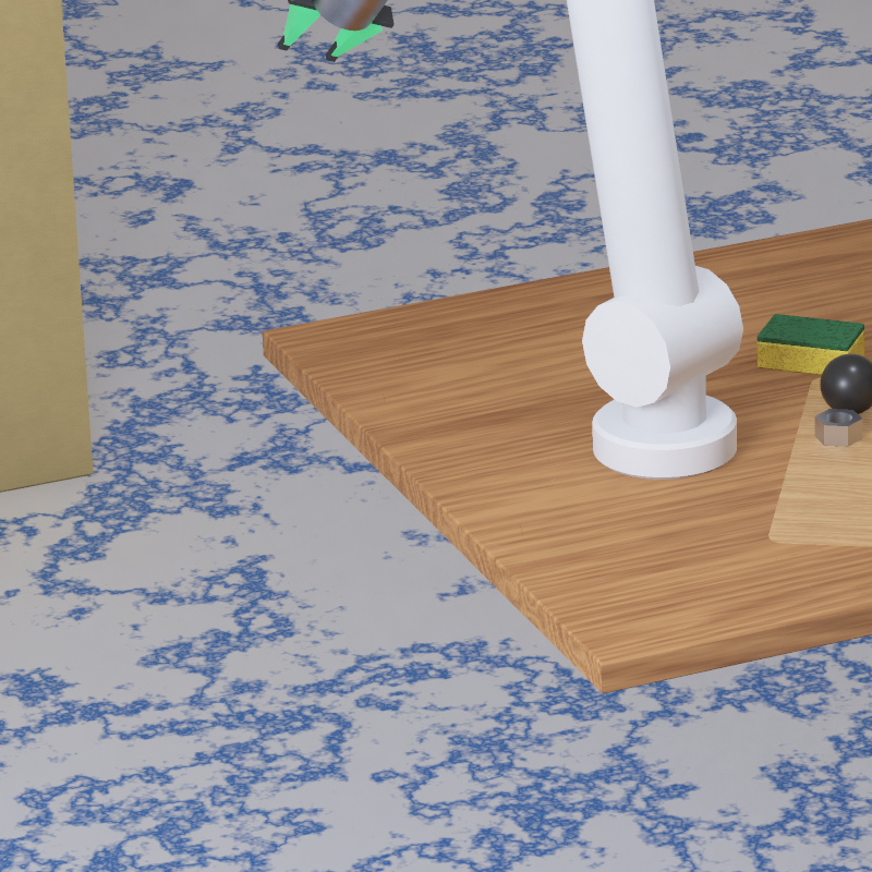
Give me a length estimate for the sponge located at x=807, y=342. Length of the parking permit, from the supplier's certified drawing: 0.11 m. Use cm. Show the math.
Depth ≈ 481.8 cm
Opposite edges: (757, 339), (863, 351)
Size in pixels = √((863 − 757)² + (351 − 339)²) = 107 px
Focal length ≈ 5090 px
Physical size = depth × size in pixels / focal length = 481.8 × 107 / 5090 = 10.1 cm
